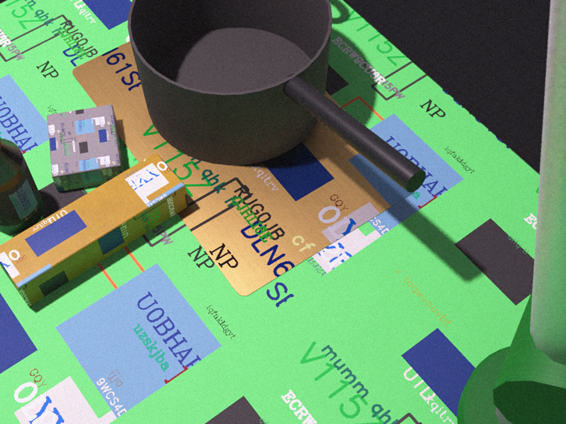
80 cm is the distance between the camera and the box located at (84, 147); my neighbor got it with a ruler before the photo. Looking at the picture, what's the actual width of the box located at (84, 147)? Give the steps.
Depth = 80.0 cm (your figure)
Edges: (50, 153), (119, 142)
Span in pixels = sqrt((119 - 50)^2 + (153 - 142)^2) = 70 px
Focal length: about 860 px
Real span = depth * span in pixels / focal length = 80.0 * 70 / 860 = 6.5 cm
